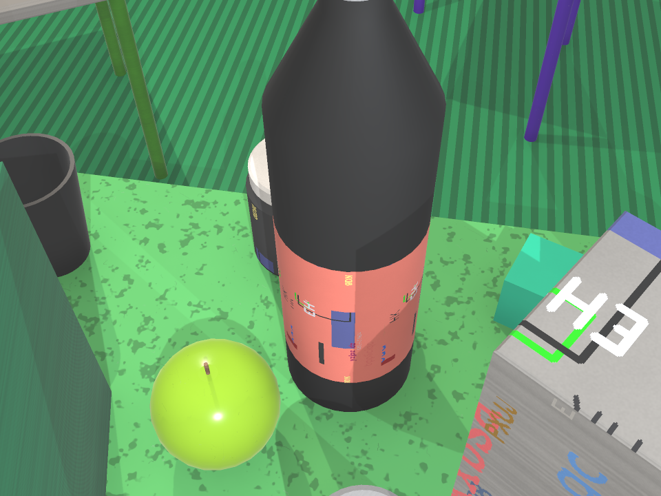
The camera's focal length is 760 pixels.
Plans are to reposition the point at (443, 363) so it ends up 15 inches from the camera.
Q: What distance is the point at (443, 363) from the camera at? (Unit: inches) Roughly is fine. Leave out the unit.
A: 21
